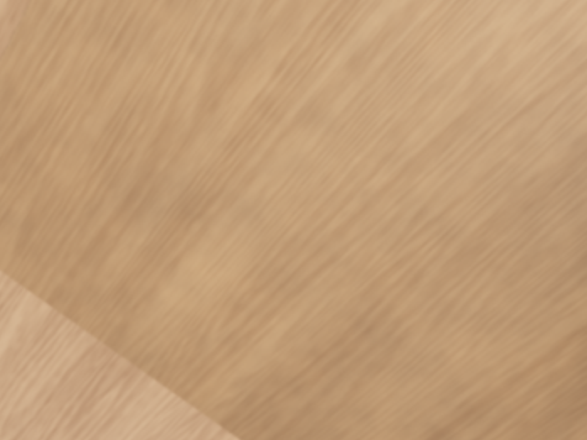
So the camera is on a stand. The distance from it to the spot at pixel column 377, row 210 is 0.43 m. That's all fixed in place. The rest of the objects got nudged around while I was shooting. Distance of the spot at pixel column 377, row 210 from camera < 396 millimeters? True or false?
false
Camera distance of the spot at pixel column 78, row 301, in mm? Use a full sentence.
The spot at pixel column 78, row 301 has a depth from the camera of 549 millimeters.
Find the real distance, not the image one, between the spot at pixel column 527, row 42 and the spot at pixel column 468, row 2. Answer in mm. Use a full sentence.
The vector from the spot at pixel column 527, row 42 to the spot at pixel column 468, row 2 has a length of 50 millimeters.
